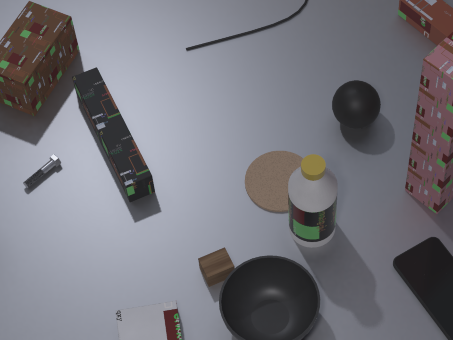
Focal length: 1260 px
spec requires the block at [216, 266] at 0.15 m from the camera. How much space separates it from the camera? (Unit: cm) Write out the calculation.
True size ≈ 4.1 cm
Opposite edges: (201, 273), (231, 260)
Apparent size = √((231 − 201)² + (273 − 260)²) = 33 px
Distance = focal length × true size / apparent size = 1260 × 4.1 / 33 = 156.5 cm
